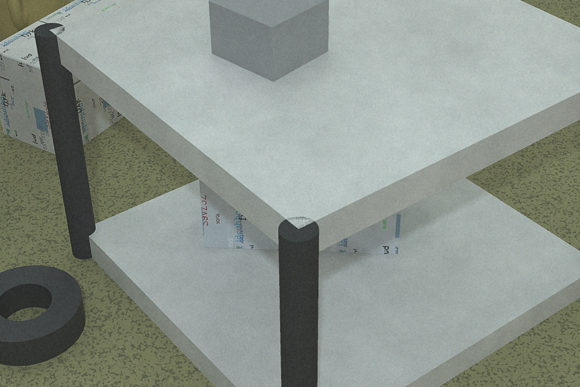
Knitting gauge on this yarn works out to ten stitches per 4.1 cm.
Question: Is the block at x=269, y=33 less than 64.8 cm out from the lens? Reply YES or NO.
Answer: YES.

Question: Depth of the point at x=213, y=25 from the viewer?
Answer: 53.7 cm.

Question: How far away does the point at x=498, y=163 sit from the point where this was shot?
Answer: 74.3 cm.

